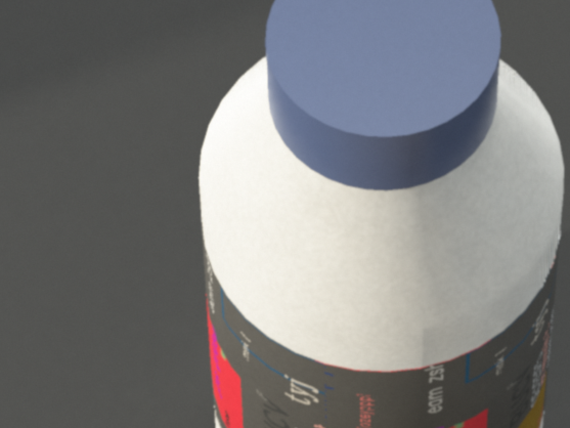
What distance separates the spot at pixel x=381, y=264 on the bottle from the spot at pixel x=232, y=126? I get 2.9 cm.
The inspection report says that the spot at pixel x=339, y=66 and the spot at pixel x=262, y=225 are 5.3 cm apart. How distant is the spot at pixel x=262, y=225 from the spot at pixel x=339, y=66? That's given as 5.3 cm.
